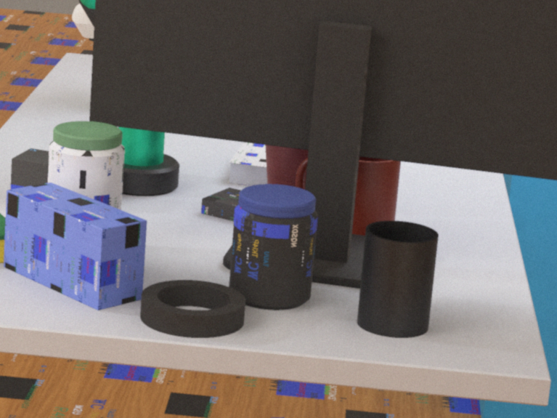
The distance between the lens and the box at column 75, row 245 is 6.1 ft.
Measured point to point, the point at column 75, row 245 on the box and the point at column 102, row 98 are 0.9 ft apart.
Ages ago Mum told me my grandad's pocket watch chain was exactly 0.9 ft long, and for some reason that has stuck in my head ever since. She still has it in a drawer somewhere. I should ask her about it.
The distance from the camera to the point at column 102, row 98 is 6.7 ft.
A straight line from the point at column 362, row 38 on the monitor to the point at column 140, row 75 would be 0.9 ft long.
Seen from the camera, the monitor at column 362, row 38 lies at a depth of 6.4 ft.
